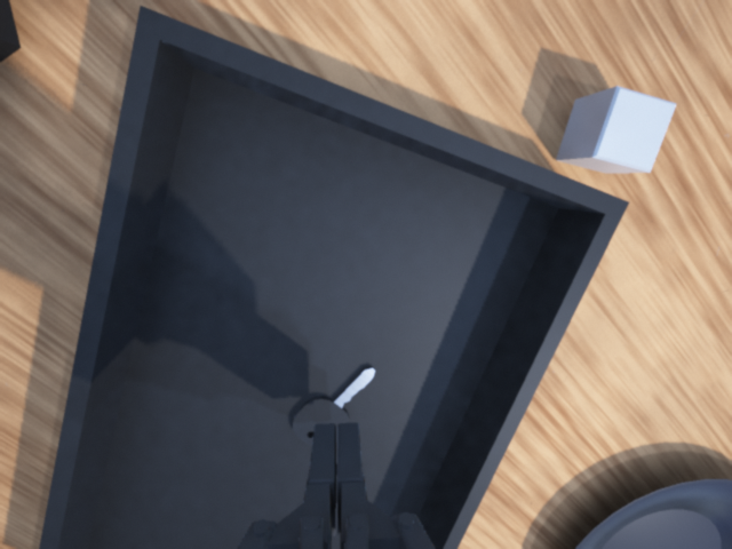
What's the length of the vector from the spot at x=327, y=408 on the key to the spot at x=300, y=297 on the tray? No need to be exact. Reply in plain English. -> Around 6 cm.
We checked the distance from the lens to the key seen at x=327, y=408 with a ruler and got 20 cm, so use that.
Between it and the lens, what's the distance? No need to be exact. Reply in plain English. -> It's 20 cm away.
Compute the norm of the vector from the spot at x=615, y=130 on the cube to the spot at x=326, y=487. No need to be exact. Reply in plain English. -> I get 19 cm.
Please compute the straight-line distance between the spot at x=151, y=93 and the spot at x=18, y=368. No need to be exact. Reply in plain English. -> It comes to 16 cm.
